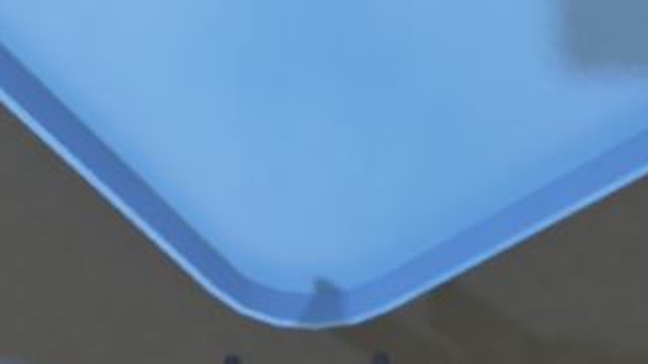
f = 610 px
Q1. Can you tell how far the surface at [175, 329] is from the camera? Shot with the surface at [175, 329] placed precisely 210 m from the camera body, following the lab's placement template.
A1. That 210 m doesn't fit this picture. I'd estimate 210 millimeters.

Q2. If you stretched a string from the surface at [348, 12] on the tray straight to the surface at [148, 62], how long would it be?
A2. About 53 millimeters, straight-line.

